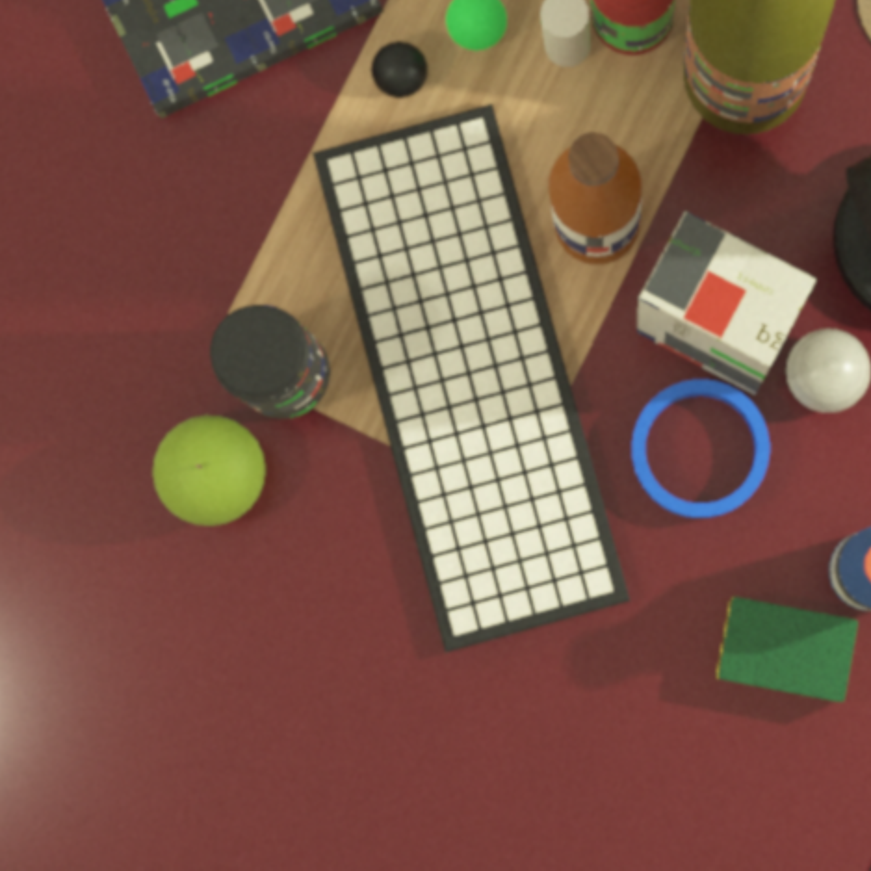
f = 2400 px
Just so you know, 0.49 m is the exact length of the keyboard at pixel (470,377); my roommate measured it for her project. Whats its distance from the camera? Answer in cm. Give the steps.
True size = 49.0 cm (as stated)
Endpoints: (402, 129), (537, 626)
Size in pixels = √((537 - 402)² + (626 - 129)²) = 515 px
Depth = focal length · true size / size in pixels = 2400 · 49.0 / 515 = 228.3 cm
